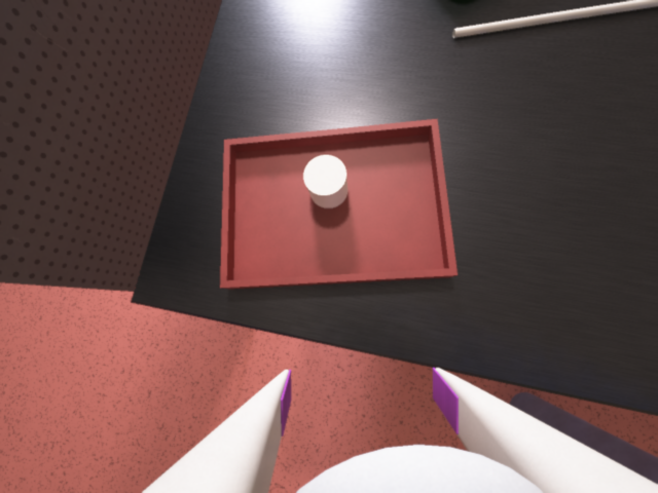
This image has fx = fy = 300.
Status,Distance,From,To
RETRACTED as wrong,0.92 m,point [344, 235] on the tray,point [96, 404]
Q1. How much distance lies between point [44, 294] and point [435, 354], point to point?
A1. 1.329 m

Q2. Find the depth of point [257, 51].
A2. 0.241 m

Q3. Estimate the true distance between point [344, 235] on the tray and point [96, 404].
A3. 1.146 m

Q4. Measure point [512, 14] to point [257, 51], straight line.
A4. 0.195 m

